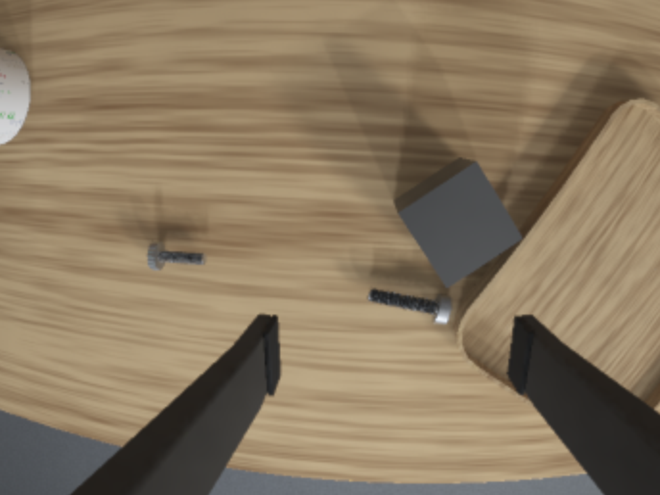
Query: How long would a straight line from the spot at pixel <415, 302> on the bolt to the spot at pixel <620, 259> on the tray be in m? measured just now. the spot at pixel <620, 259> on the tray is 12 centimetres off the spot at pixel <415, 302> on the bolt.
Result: No need to estimate: it's 0.12 m.
